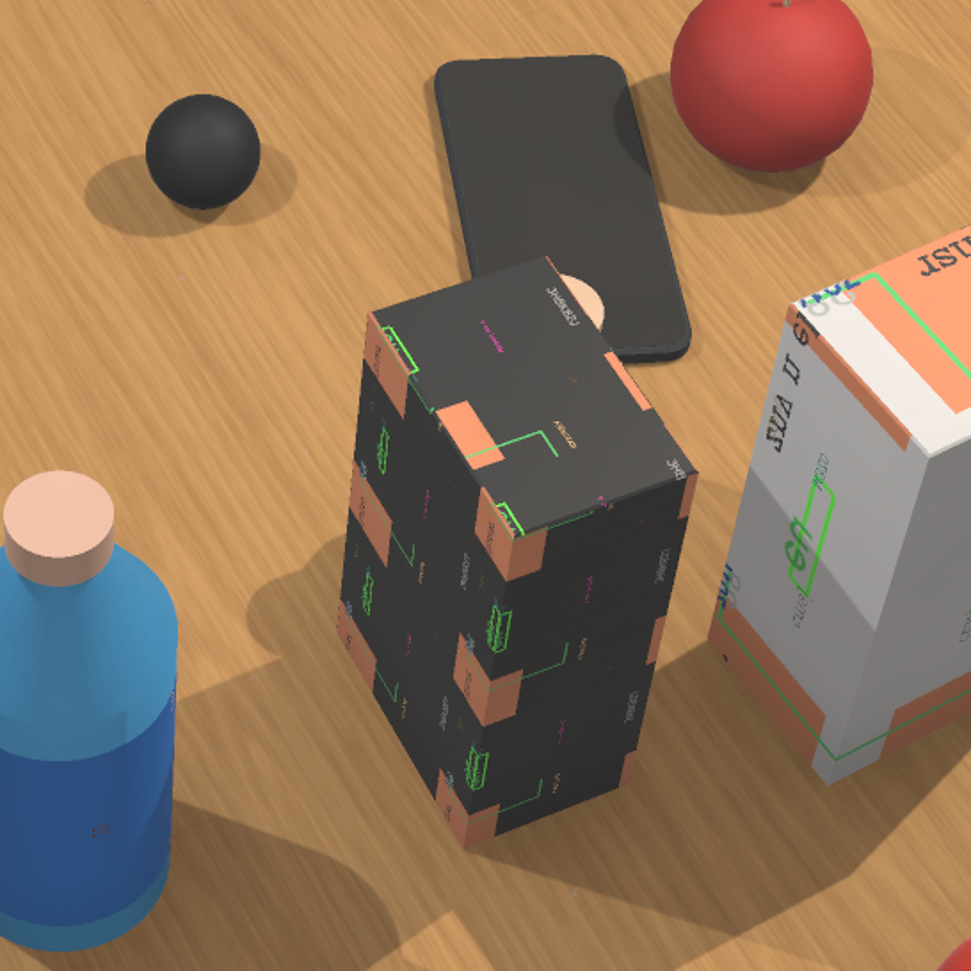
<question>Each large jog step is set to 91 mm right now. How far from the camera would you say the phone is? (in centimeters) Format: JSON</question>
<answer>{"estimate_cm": 118}</answer>
